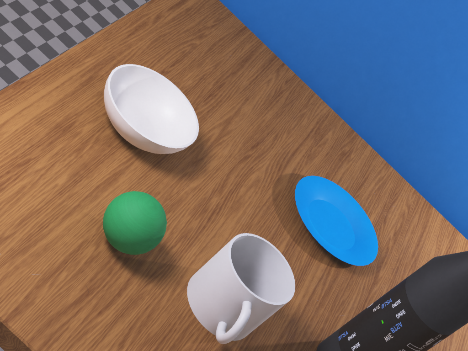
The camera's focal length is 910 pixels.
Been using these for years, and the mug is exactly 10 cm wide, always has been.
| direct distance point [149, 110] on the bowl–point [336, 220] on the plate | 26 cm |
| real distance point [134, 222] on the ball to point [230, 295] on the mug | 11 cm |
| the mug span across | 10 cm |
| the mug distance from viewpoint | 80 cm |
